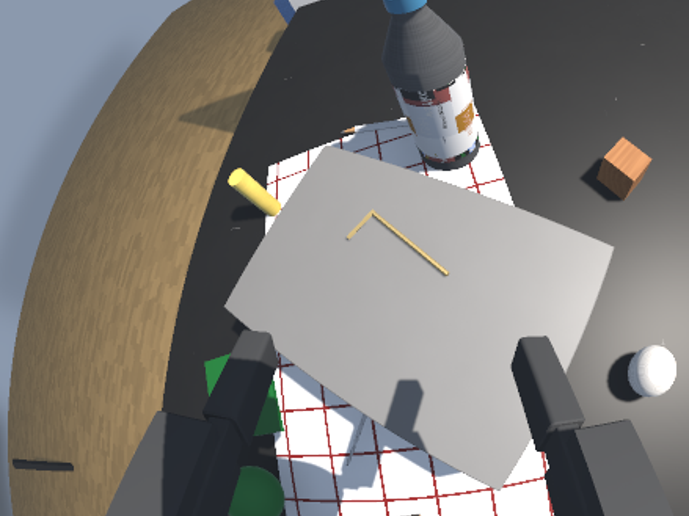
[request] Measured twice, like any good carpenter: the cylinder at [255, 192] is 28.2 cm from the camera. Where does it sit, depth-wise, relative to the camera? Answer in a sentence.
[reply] The distance between the lens and the cylinder at [255, 192] is 28.2 cm.
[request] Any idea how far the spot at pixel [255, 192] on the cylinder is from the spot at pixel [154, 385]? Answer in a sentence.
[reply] A straight line from the spot at pixel [255, 192] on the cylinder to the spot at pixel [154, 385] would be 112.8 cm long.
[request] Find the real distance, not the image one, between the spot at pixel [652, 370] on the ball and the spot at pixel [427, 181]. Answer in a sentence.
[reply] The 3D distance between the spot at pixel [652, 370] on the ball and the spot at pixel [427, 181] comes to 16.7 cm.
